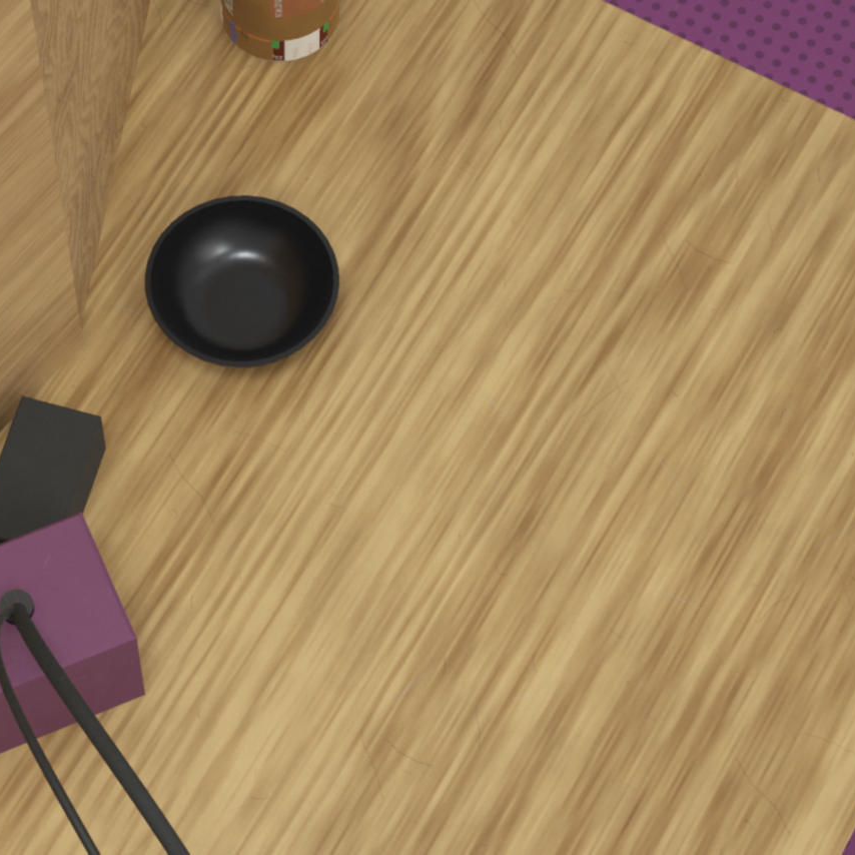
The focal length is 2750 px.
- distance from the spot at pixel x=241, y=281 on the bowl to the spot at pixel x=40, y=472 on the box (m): 0.16
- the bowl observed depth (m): 1.45
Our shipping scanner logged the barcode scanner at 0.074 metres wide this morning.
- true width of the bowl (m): 0.1
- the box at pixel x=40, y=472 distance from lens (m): 1.36
